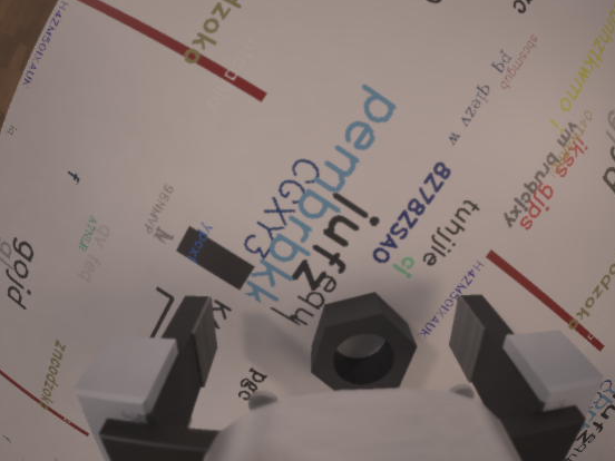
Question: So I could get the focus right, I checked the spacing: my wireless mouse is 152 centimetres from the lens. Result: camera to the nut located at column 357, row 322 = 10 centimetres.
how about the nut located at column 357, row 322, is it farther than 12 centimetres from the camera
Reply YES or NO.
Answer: NO

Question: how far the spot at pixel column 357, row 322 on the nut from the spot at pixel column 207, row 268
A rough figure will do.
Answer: 5 centimetres

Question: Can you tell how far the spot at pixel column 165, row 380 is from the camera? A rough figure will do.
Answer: 7 centimetres

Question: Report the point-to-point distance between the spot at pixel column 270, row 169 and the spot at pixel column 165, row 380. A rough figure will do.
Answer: 6 centimetres

